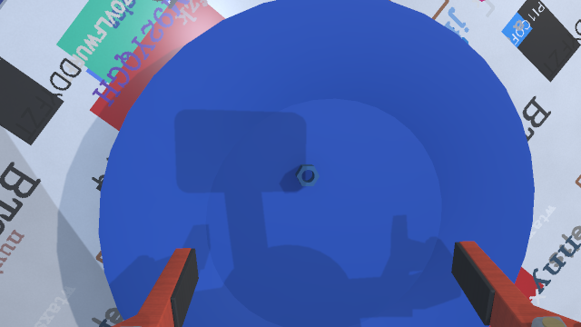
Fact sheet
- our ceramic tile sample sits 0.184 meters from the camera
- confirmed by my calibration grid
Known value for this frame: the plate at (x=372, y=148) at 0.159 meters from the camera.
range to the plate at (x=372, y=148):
0.159 meters
